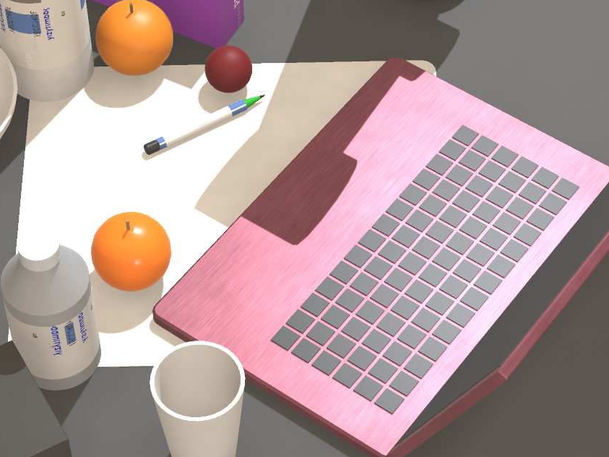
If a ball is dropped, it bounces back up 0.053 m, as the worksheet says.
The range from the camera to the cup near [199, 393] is 1.4 m.
